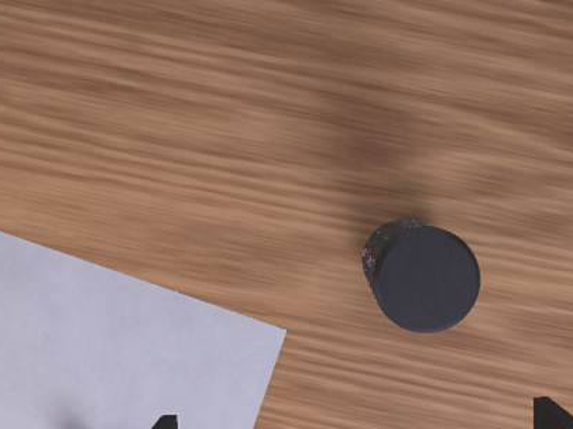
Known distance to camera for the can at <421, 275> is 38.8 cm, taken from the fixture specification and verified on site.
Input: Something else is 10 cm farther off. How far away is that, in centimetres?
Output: 48.8 cm
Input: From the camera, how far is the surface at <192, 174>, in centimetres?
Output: about 54.1 cm
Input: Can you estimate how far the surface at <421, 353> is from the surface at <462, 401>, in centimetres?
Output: about 7.3 cm
